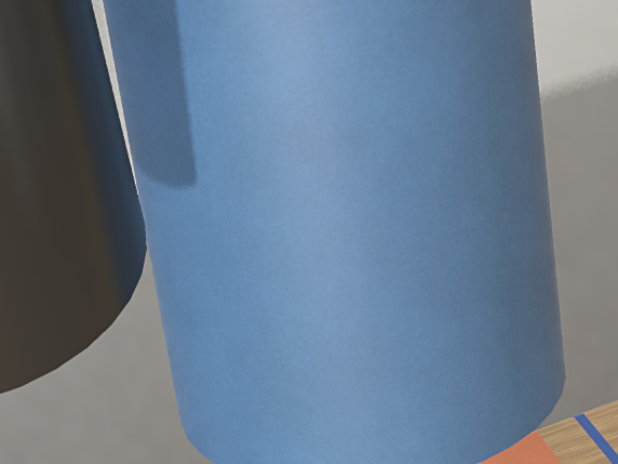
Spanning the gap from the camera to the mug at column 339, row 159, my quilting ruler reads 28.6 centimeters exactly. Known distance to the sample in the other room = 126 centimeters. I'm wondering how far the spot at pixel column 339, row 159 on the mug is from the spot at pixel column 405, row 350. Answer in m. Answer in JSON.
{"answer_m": 0.034}
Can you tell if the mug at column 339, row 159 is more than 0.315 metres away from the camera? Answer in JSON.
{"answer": false}
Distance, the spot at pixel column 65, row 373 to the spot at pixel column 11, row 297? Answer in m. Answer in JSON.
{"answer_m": 0.618}
